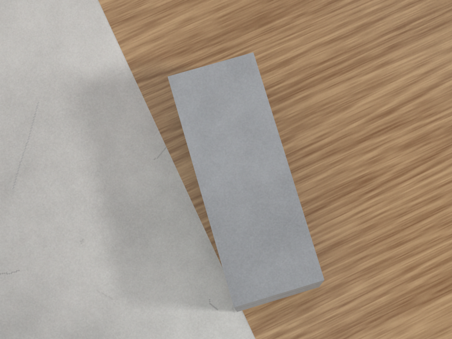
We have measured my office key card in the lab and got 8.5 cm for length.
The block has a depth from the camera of 35.5 cm.
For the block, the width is 3.8 cm.
